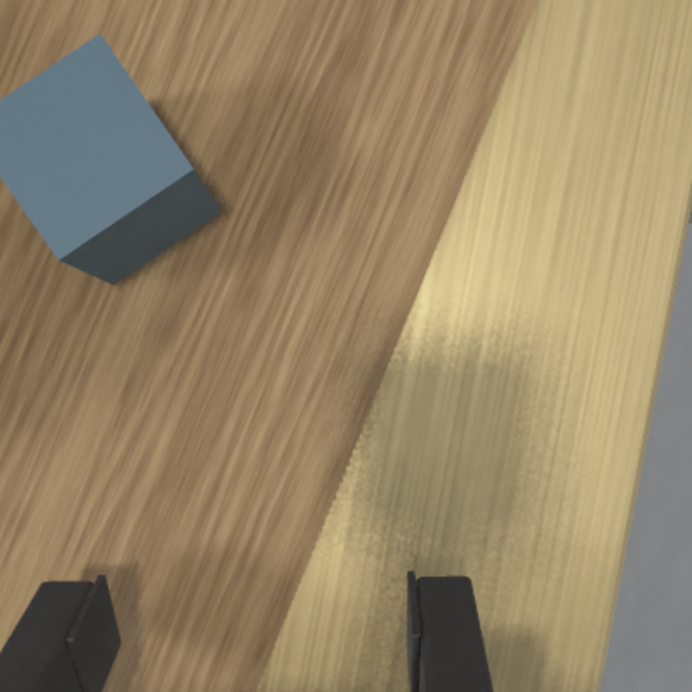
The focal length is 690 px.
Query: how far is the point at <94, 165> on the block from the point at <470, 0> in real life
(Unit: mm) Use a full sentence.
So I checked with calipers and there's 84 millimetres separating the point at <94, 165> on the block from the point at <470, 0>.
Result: The 3D distance between the point at <94, 165> on the block and the point at <470, 0> comes to 84 millimetres.
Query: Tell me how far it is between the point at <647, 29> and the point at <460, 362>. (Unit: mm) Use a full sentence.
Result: Between the point at <647, 29> and the point at <460, 362>, the distance is 80 millimetres.
